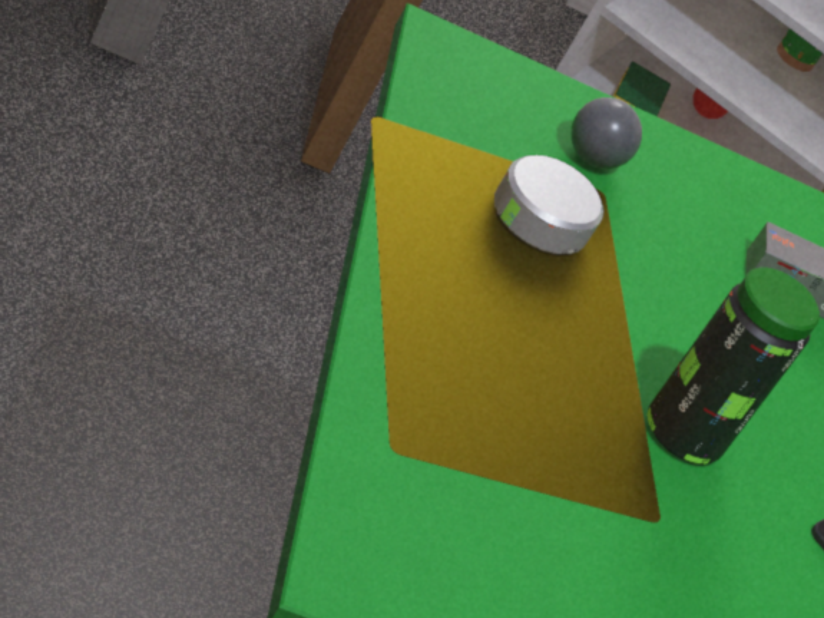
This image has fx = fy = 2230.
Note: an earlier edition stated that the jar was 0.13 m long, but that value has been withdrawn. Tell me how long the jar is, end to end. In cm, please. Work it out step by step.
Depth ≈ 164.8 cm
Endpoints: (672, 452), (795, 280)
Span in the image = √((795 - 672)² + (452 - 280)²) = 211 px
Physical span = depth × span in the image / focal length = 164.8 × 211 / 2230 = 15.6 cm
